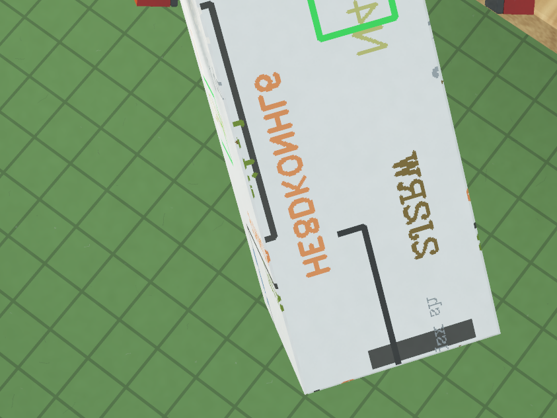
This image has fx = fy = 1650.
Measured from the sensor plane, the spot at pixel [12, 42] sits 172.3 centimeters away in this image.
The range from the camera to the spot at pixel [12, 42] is 172.3 centimeters.
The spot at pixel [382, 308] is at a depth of 48.4 centimeters.
